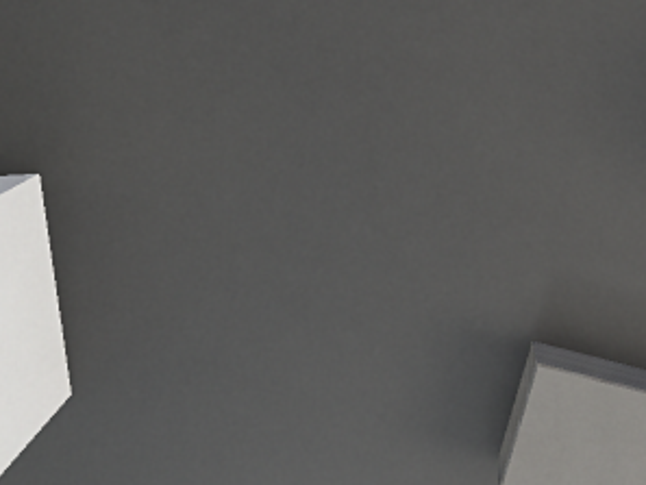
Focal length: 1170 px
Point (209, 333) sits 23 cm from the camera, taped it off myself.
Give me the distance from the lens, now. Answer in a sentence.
Point (209, 333) is at a depth of 23 cm.
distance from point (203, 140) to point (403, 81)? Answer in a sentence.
The distance from point (203, 140) to point (403, 81) is 3.9 cm.
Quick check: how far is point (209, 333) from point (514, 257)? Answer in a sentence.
Going straight from point (209, 333) to point (514, 257) covers 6 cm.
